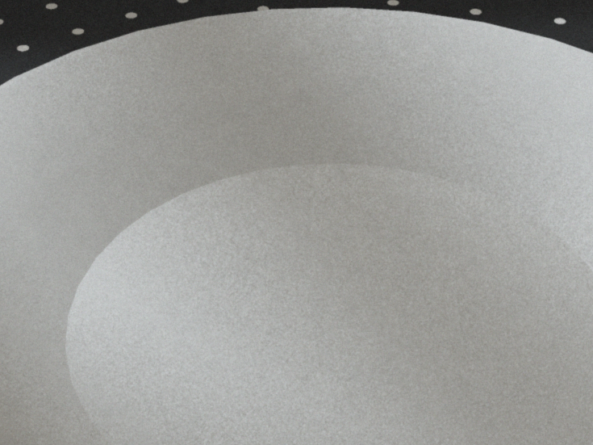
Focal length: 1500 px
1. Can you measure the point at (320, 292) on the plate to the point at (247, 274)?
1.4 centimeters.
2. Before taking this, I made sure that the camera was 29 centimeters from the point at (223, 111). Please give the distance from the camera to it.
29 centimeters.
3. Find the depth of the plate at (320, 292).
25.7 centimeters.
